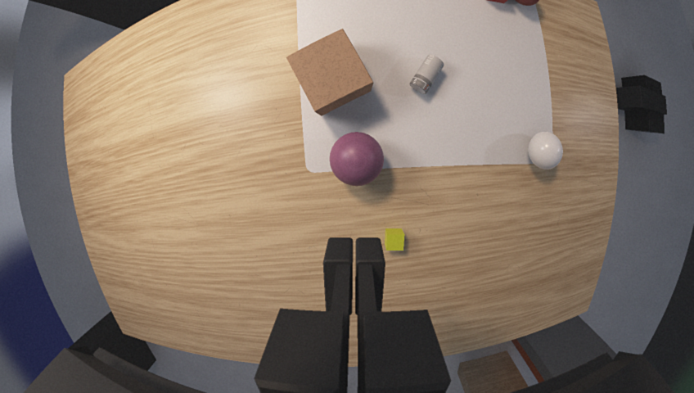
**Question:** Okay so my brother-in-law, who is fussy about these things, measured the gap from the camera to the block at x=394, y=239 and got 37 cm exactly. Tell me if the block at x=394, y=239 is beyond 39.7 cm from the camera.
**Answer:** No

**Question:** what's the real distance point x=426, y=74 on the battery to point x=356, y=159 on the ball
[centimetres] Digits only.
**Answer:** 15.6

